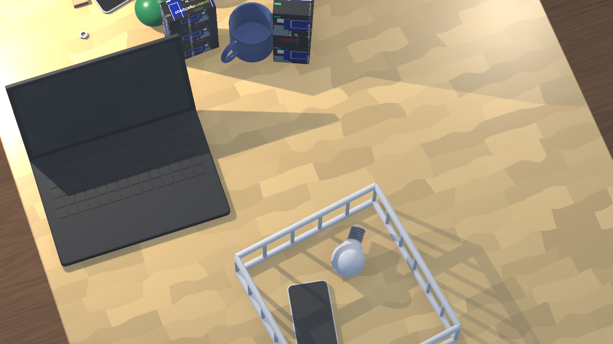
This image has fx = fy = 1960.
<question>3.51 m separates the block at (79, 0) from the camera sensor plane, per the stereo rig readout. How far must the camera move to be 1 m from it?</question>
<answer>2.51 m</answer>
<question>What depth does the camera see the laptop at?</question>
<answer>3.4 m</answer>
